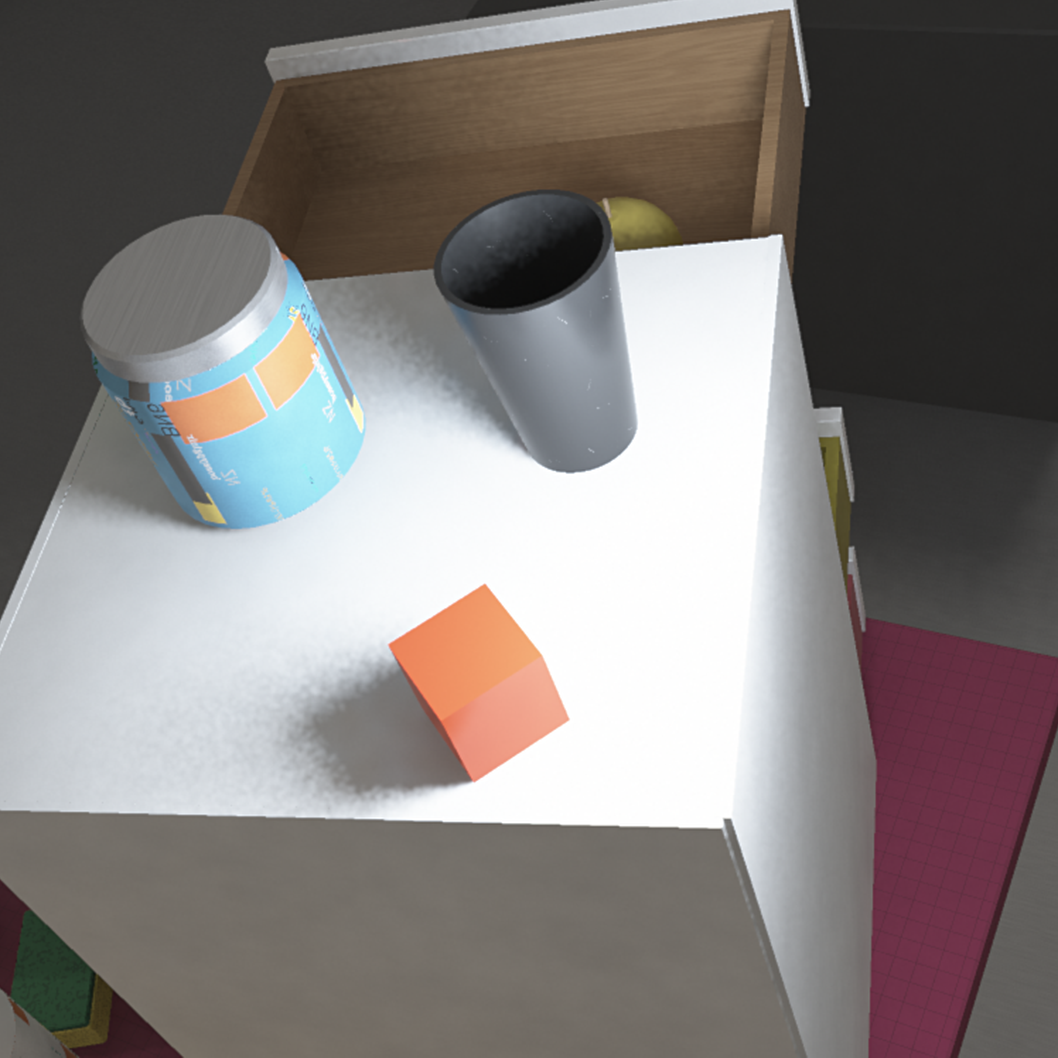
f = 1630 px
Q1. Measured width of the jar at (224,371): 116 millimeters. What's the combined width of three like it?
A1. 348 millimeters

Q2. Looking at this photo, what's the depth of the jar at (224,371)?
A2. around 832 millimeters

